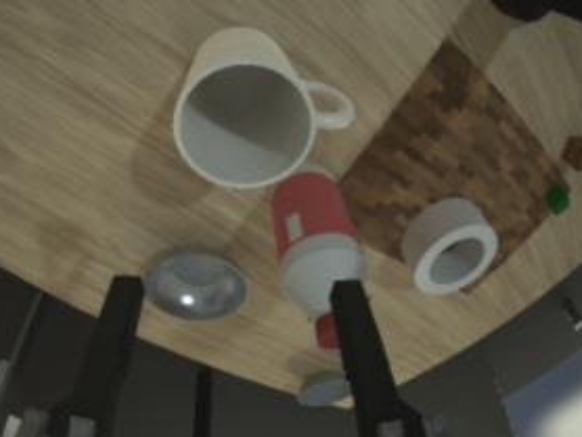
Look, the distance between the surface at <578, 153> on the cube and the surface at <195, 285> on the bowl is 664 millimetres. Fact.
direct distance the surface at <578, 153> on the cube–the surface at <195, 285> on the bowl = 664 millimetres
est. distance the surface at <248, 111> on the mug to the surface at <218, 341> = 473 millimetres
